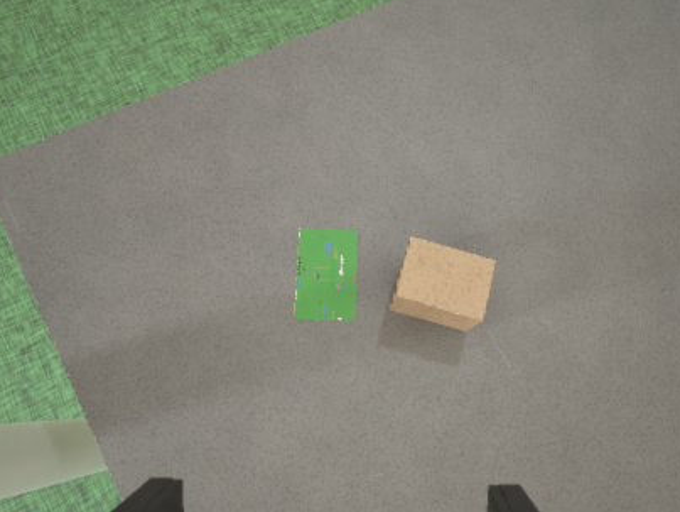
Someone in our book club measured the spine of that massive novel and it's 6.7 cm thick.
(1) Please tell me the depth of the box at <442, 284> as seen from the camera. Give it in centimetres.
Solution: 33.4
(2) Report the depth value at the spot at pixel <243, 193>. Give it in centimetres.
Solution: 42.5
